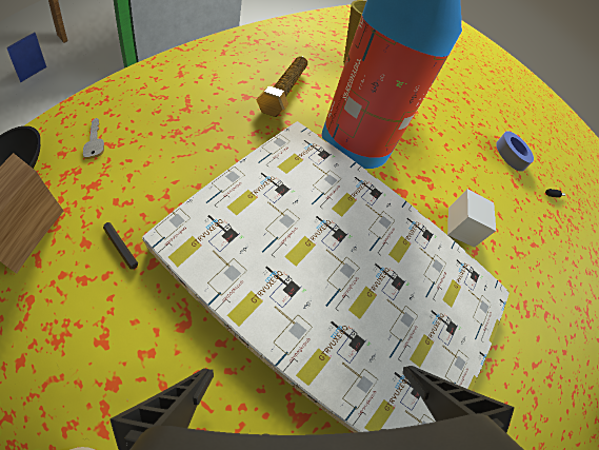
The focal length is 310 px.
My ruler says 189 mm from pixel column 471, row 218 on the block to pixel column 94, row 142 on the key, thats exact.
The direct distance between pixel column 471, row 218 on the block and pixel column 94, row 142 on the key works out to 189 mm.
